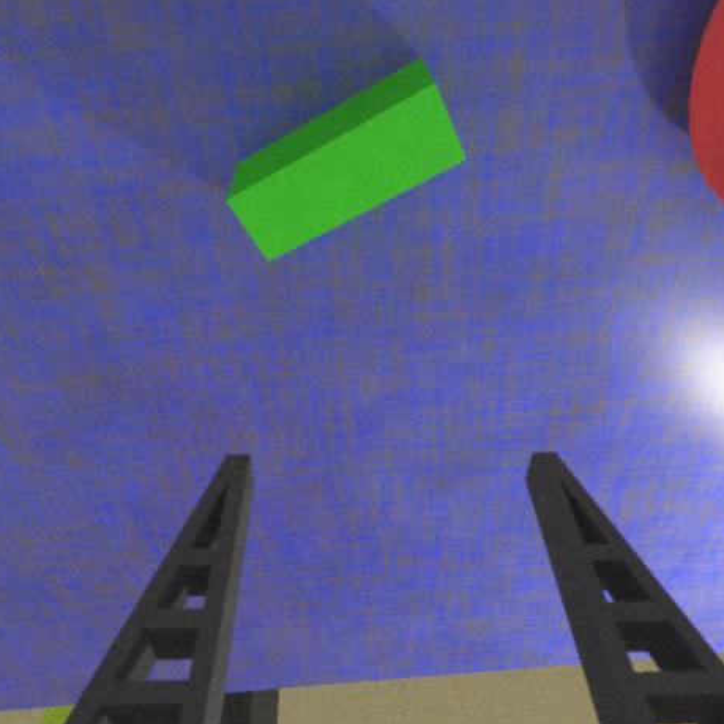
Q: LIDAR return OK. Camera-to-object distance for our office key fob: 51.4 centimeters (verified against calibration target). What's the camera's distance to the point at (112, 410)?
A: 36.4 centimeters from the camera.
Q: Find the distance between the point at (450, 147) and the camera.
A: Looks like 23.7 centimeters.
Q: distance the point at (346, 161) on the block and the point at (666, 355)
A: It's about 23.5 centimeters.
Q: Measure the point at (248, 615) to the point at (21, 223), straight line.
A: Somewhere around 36.8 centimeters.
